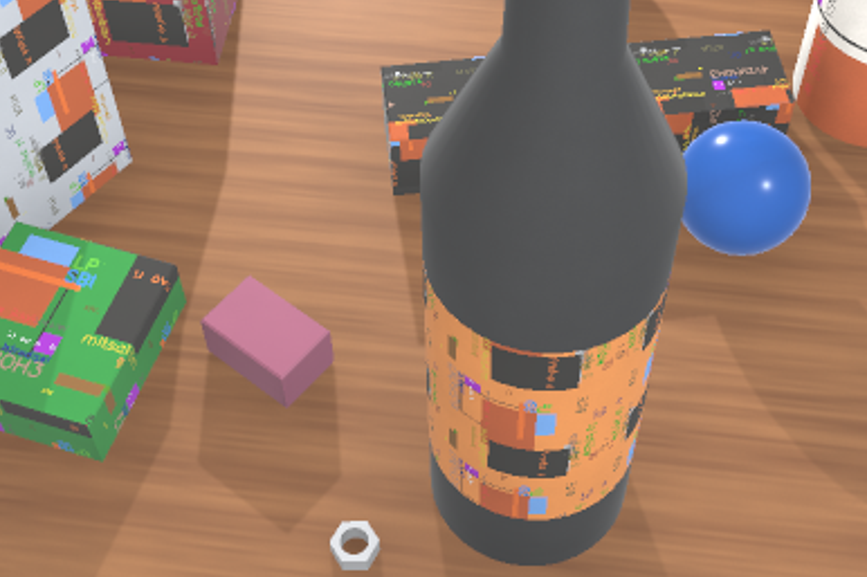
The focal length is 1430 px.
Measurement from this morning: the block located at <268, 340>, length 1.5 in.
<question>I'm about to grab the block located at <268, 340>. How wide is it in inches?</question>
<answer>1 in</answer>
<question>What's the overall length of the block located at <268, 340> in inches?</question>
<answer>It's 1.5 in long.</answer>
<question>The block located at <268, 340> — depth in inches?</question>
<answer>It's 17.4 in away.</answer>
